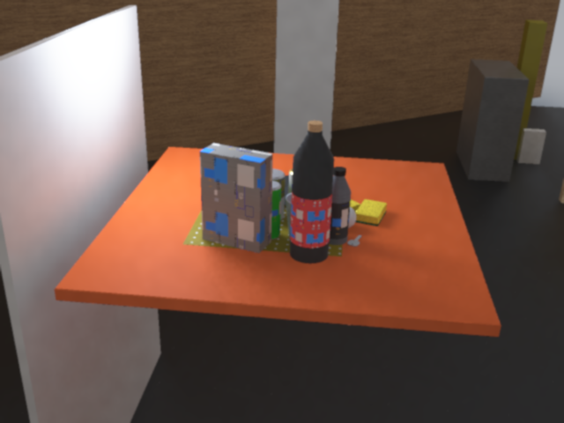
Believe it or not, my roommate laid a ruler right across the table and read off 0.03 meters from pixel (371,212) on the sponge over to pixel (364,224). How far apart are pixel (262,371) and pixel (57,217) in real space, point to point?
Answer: 1.04 meters
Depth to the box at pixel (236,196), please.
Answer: 1.25 meters
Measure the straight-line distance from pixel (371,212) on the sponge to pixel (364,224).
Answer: 0.03 meters
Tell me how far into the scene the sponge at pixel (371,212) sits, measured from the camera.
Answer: 1.41 meters
